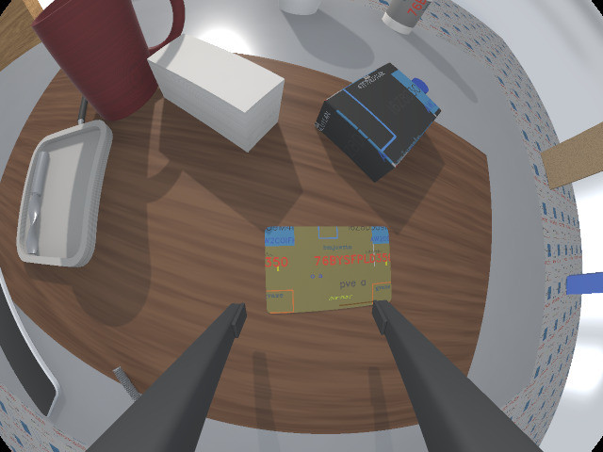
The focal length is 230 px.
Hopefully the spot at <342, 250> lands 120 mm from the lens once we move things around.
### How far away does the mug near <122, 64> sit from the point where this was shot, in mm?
The mug near <122, 64> has a depth from the camera of 93 mm.

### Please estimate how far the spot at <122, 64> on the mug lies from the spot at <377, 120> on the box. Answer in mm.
Between the spot at <122, 64> on the mug and the spot at <377, 120> on the box, the distance is 182 mm.

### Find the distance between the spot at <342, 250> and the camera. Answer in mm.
The camera is separated from the spot at <342, 250> by 147 mm.

